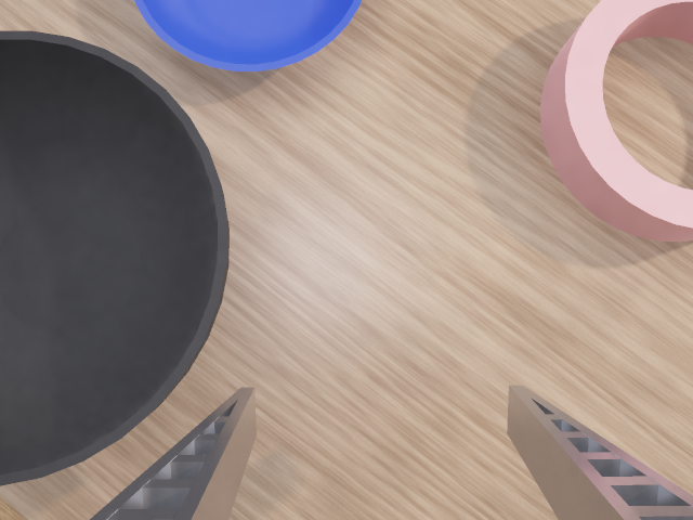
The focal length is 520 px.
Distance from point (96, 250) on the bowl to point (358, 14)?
14.6 cm
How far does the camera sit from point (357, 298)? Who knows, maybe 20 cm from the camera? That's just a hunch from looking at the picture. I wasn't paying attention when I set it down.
20.8 cm
